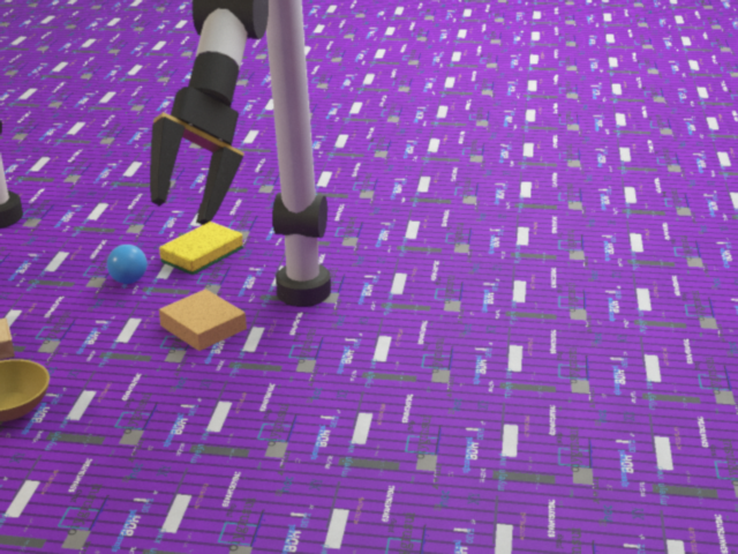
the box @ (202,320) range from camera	1476 mm
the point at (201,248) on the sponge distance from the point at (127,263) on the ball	121 mm
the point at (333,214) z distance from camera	1811 mm
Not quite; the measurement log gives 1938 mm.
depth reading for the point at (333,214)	1938 mm
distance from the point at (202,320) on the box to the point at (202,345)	39 mm
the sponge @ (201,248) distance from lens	1771 mm
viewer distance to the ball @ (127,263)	1694 mm
